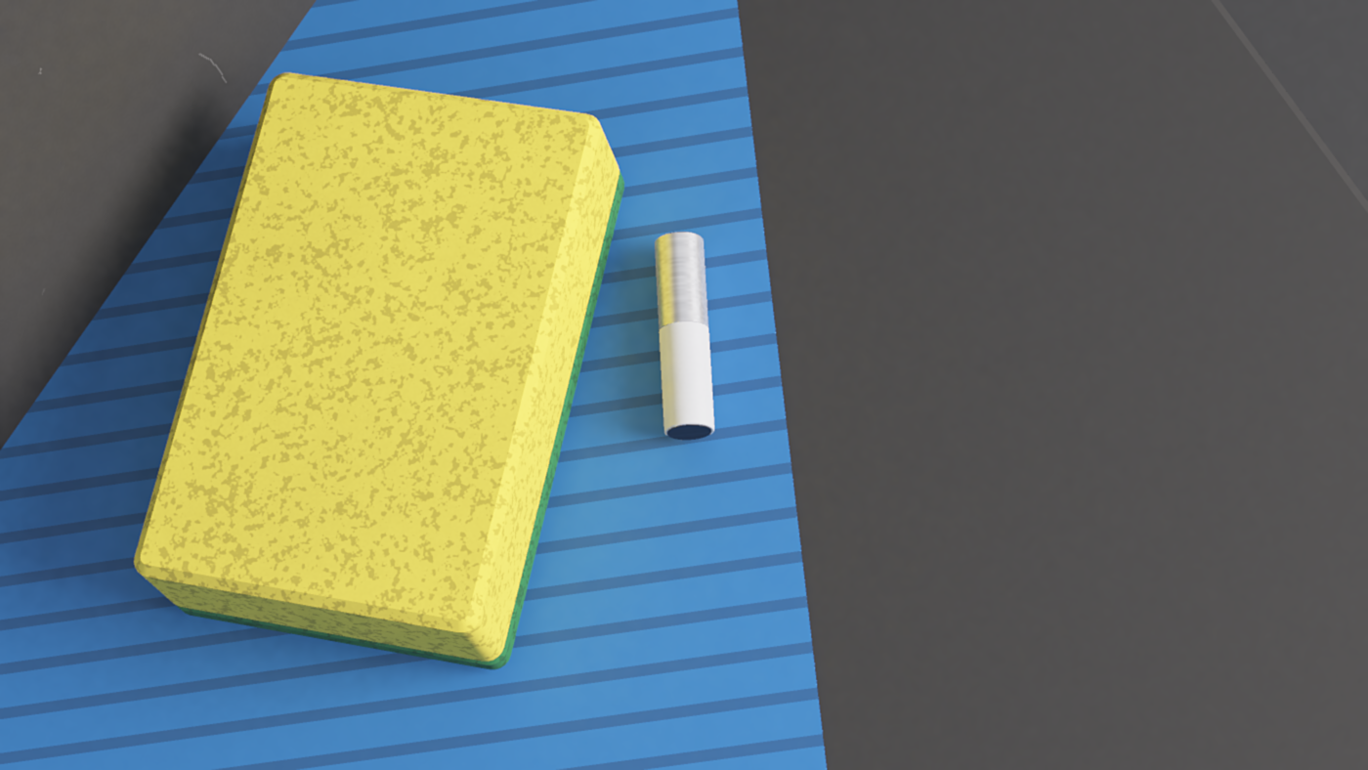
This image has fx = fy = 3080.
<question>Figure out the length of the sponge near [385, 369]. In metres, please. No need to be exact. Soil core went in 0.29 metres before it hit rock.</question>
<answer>0.12 metres</answer>
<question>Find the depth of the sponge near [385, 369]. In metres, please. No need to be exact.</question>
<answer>0.63 metres</answer>
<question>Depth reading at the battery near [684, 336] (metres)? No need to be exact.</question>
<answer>0.65 metres</answer>
